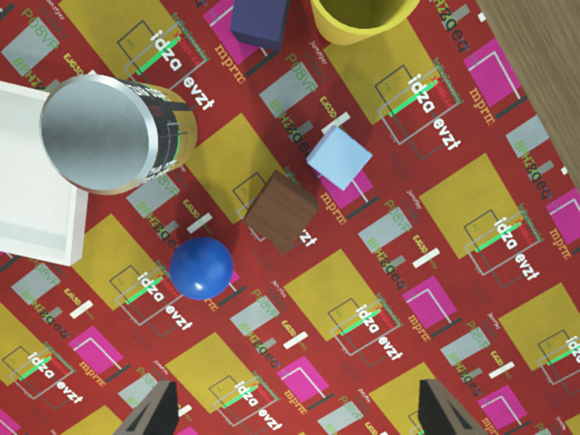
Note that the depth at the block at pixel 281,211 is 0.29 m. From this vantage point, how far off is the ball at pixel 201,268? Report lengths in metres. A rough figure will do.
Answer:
Approximately 0.3 m
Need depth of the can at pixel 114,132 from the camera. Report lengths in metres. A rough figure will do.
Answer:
Approximately 0.22 m
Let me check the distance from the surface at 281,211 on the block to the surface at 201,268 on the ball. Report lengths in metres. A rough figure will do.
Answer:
Approximately 0.08 m
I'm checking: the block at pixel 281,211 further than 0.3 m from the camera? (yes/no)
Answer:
No
